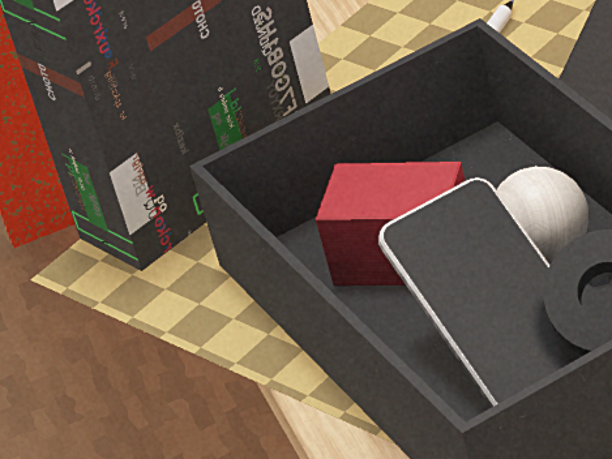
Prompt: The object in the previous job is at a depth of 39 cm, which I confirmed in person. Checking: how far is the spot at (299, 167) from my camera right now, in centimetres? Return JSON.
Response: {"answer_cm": 168}

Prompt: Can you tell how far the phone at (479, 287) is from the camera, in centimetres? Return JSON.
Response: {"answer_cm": 155}

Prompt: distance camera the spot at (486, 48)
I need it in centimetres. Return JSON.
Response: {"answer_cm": 170}

